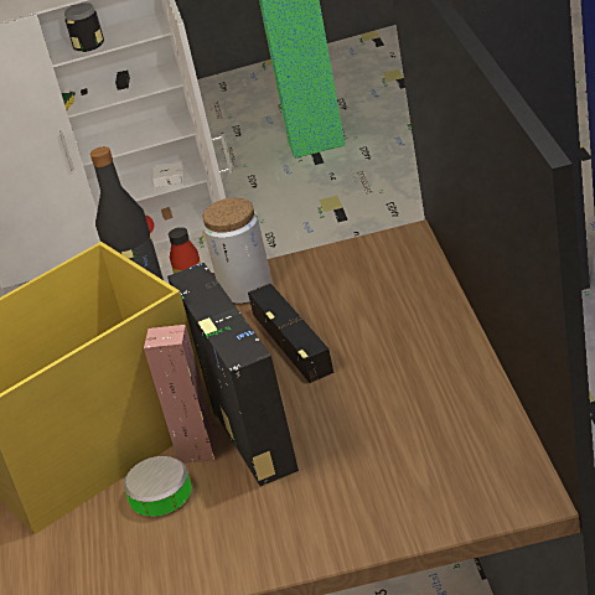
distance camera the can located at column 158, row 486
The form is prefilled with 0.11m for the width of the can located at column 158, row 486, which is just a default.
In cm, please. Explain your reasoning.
Physical size: about 8.3 cm
Endpoints: (127, 496), (188, 476)
Apparent size = sqrt((188 - 127)^2 + (496 - 476)^2) = 64 px
Focal length: about 1350 px
Distance = focal length * physical size / apparent size = 1350 * 8.3 / 64 = 175.1 cm
